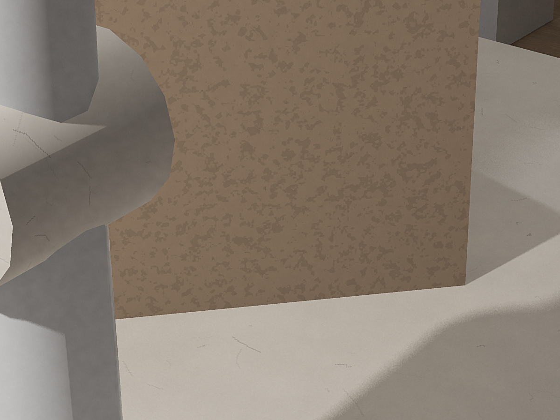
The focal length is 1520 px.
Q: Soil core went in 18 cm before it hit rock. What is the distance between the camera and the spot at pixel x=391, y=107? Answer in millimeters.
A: 730 mm or so.
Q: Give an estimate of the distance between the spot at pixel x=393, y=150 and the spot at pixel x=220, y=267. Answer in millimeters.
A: About 104 mm, straight-line.
